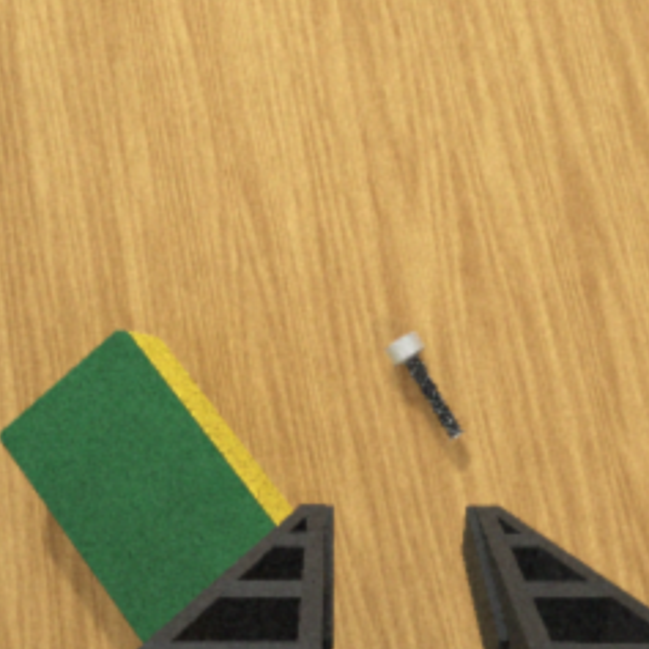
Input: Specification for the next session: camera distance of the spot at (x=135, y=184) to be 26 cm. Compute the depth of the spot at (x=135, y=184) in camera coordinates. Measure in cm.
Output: 33.8 cm
